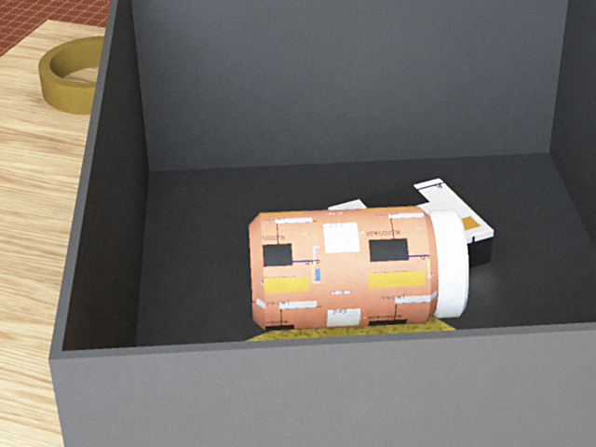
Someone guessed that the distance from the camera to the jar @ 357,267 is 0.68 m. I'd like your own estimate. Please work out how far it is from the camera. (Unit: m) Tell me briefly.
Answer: I'd say 0.57 m.
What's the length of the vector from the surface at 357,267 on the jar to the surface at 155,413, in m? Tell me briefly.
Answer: Looks like 0.18 m.
